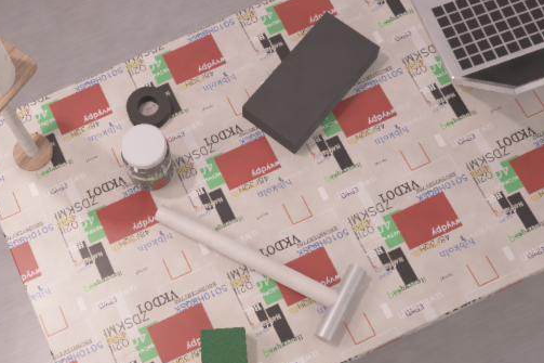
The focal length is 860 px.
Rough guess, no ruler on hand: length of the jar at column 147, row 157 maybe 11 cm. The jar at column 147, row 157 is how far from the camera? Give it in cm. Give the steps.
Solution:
Real span ≈ 9.9 cm
Edge pixels: (138, 124), (155, 190)
Span in the image = √((155 − 138)² + (190 − 124)²) = 68 px
Distance from the camera = focal length × real span / span in the image = 860 × 9.9 / 68 = 125.2 cm
